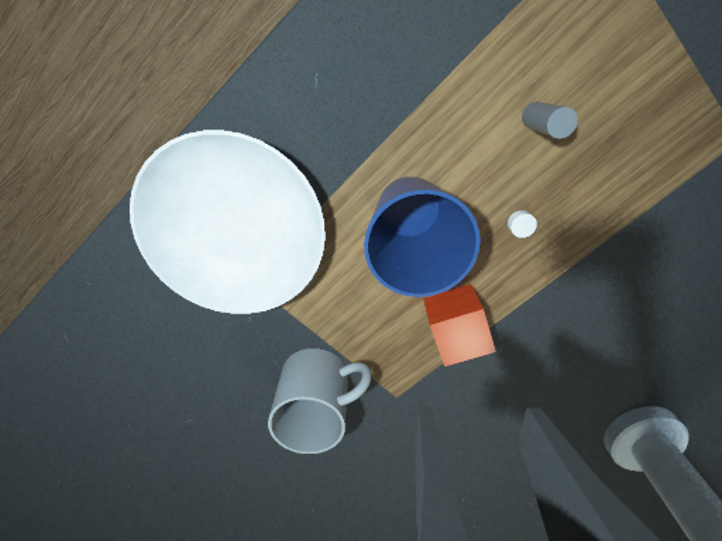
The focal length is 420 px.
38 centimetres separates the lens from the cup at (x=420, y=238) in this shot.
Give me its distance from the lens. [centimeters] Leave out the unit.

38

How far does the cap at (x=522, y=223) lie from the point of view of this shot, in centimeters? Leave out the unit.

37.4

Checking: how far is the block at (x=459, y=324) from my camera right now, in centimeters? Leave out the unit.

37.6

